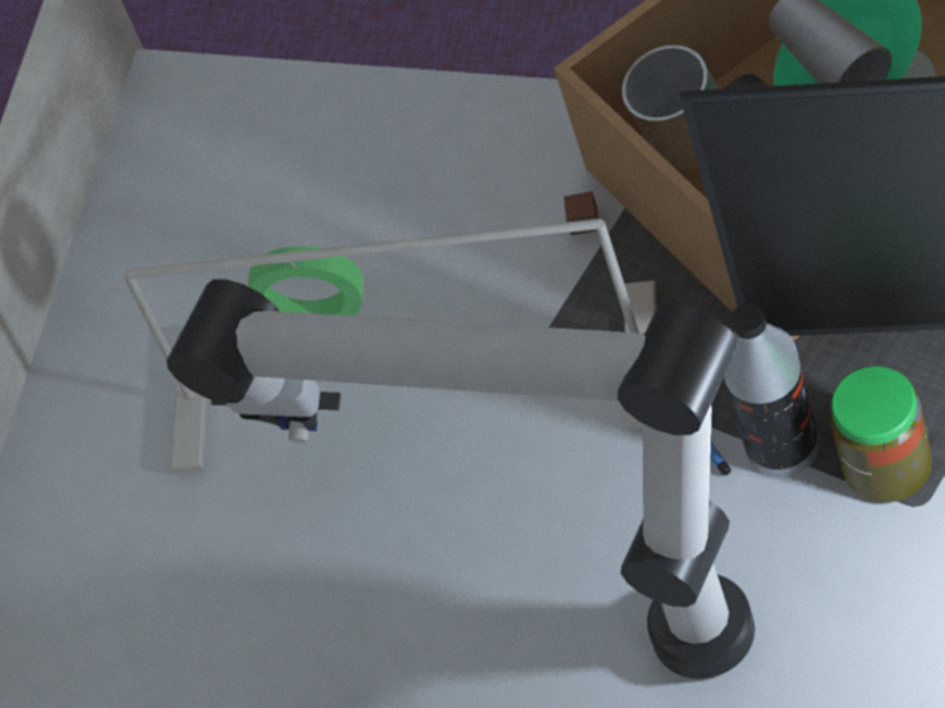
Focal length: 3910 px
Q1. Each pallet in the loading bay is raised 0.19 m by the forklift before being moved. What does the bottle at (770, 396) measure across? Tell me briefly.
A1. I'd put it at 0.07 m.

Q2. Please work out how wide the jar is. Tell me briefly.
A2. Close to 0.08 m.

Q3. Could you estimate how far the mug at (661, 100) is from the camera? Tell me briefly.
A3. The camera is 3.8 m from the mug at (661, 100).

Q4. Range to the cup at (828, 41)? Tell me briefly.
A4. Roughly 3.67 m.

